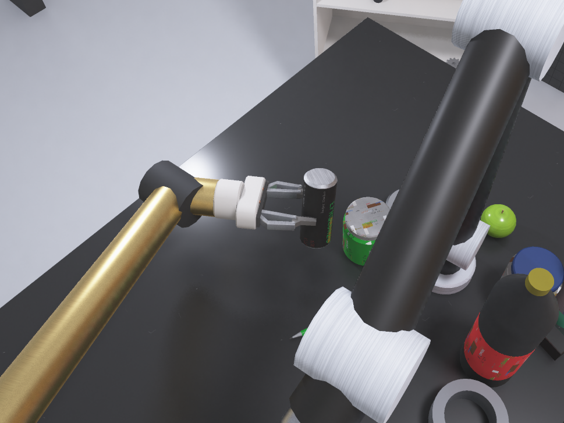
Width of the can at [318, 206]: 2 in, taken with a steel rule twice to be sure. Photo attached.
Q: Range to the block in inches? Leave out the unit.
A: 37.4
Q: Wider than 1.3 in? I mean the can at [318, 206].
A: Yes
